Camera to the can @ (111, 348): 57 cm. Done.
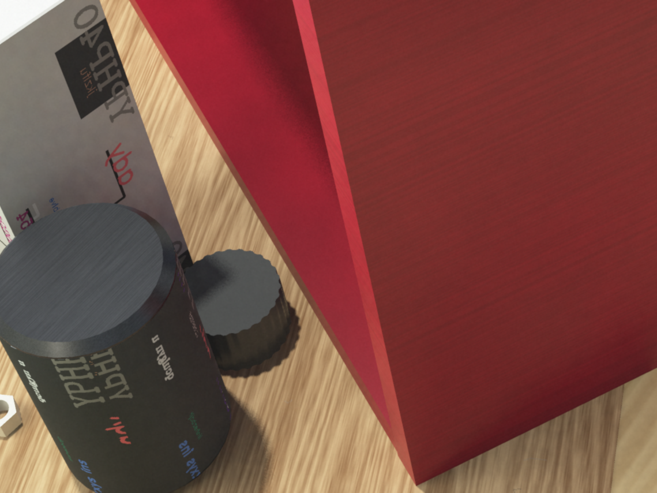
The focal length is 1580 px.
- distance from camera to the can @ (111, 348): 57 cm.
